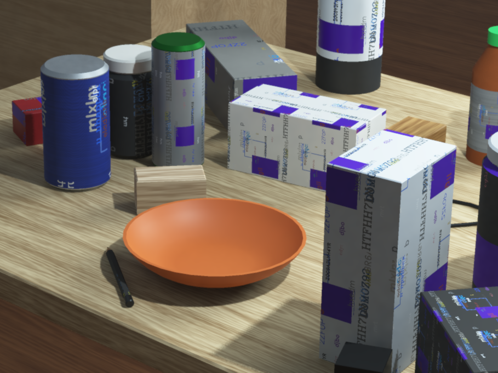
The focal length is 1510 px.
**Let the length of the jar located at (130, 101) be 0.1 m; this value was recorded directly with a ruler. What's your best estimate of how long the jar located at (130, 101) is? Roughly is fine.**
0.1 m.

